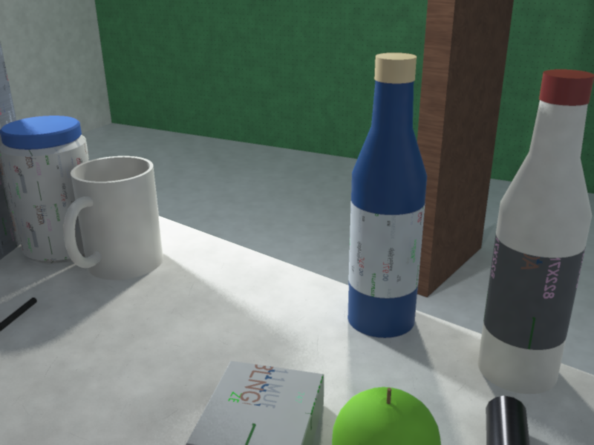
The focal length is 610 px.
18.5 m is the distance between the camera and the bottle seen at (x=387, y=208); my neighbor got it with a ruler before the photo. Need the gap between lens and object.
About 18.5 inches, going by the photo. Is 18.5 m a typo?
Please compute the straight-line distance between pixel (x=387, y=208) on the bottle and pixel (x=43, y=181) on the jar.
13.8 inches
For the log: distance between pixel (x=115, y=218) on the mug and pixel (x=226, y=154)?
134.8 inches
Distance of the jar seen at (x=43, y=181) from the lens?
23.8 inches
